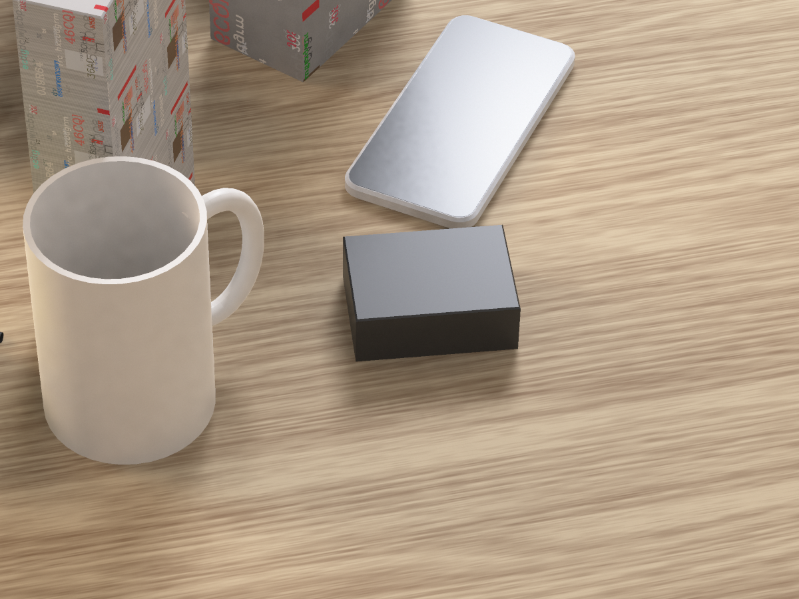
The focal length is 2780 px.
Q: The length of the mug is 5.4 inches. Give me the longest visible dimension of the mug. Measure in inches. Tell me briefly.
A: 5.4 inches end to end.
